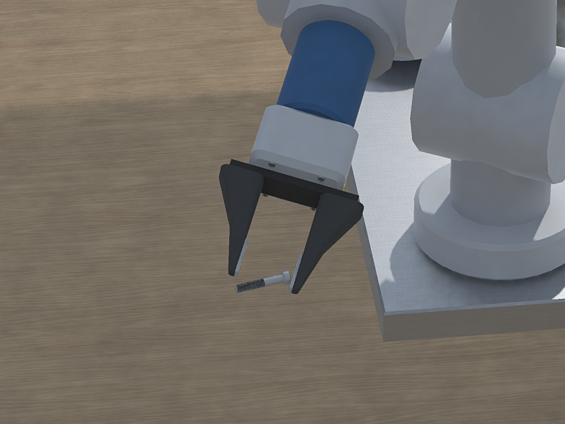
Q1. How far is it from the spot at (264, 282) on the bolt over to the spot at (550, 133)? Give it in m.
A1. 0.39 m

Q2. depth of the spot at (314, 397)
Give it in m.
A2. 3.05 m

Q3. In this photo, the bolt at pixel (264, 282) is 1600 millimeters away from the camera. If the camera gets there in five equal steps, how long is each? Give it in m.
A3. 0.32 m

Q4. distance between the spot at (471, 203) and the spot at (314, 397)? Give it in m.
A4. 1.03 m

